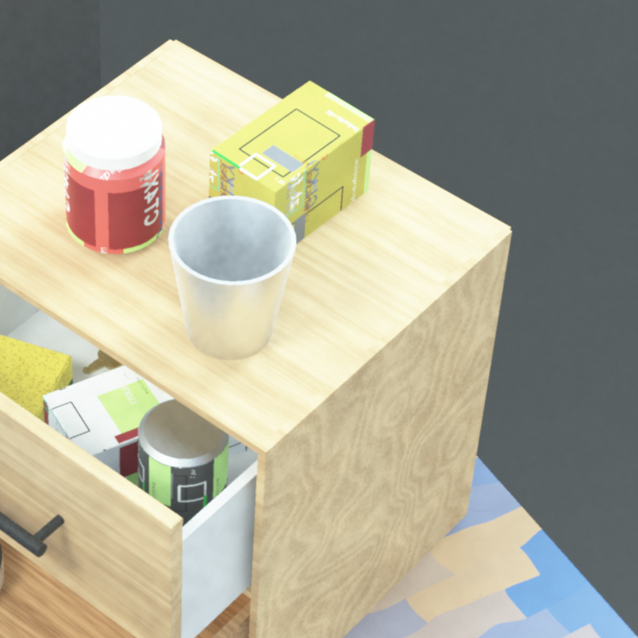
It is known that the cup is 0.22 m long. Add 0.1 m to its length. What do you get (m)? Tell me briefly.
That would be 0.32 m.
